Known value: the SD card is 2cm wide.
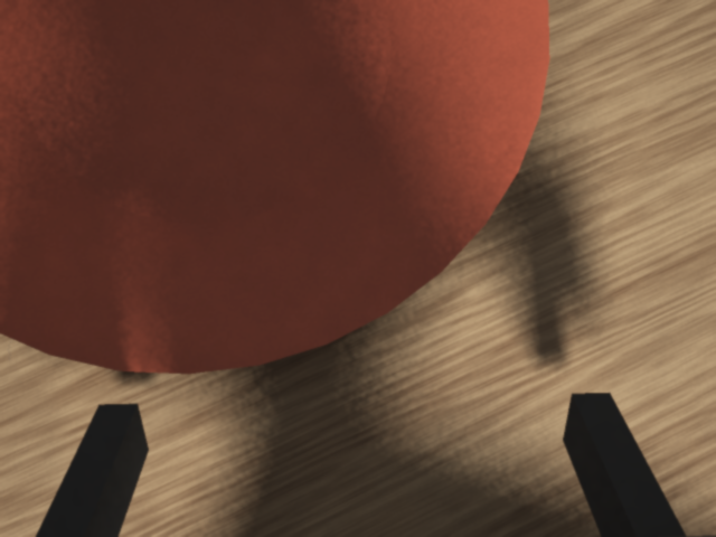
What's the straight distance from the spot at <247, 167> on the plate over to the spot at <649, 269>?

~10cm

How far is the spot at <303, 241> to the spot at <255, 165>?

roughly 2.4cm

